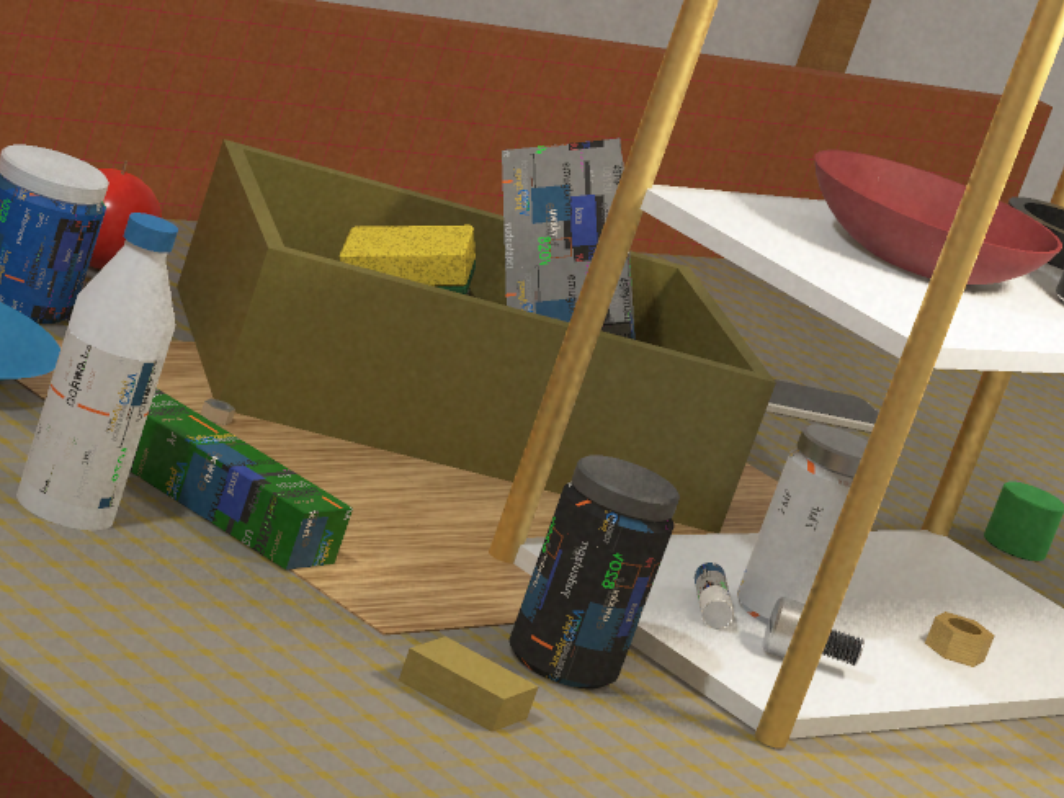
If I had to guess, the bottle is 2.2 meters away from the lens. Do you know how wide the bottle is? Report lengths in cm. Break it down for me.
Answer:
Distance from the camera ≈ 209.6 cm
Opposite edges: (58, 355), (155, 385)
Size in pixels = √((155 − 58)² + (385 − 355)²) = 102 px
Focal length ≈ 3510 px
Actual size = distance from the camera × size in pixels ÷ focal length = 209.6 × 102 ÷ 3510 = 6.1 cm
